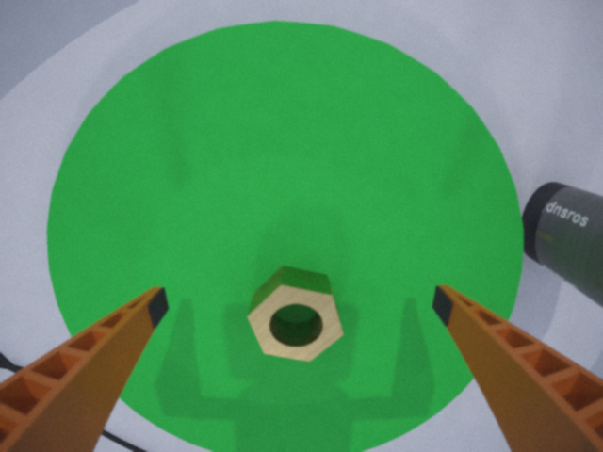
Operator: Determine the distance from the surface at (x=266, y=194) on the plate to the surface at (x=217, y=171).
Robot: 2.4 centimetres
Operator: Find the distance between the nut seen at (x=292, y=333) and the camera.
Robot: 14.8 centimetres
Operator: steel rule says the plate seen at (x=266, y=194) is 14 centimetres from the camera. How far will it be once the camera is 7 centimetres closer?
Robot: 7 centimetres
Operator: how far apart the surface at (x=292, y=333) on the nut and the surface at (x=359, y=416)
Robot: 8.8 centimetres
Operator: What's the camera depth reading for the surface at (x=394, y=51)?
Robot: 11 centimetres
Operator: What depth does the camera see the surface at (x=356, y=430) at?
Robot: 17.9 centimetres
